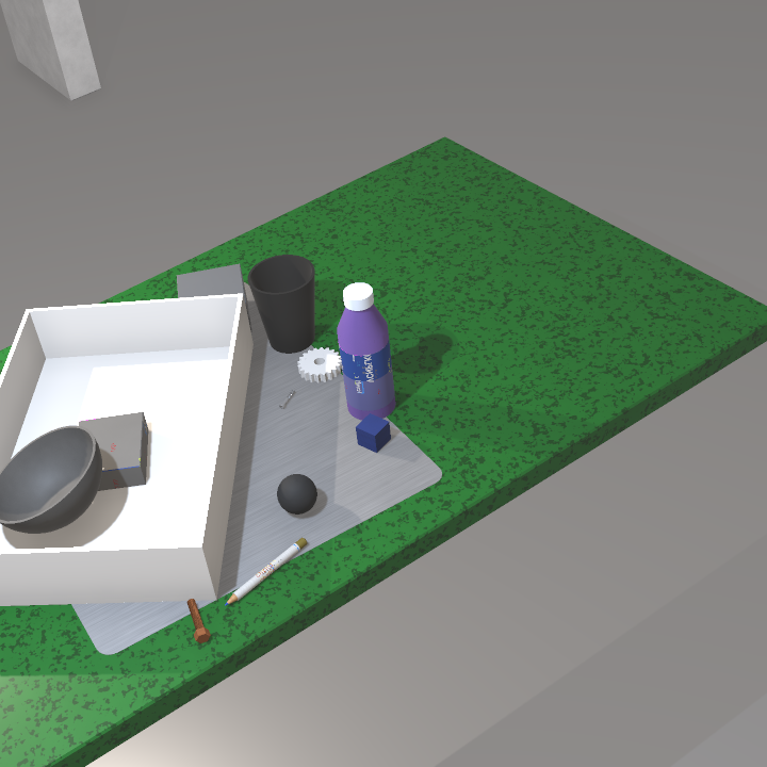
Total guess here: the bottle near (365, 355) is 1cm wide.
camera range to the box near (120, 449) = 122cm.
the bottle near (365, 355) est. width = 5cm.
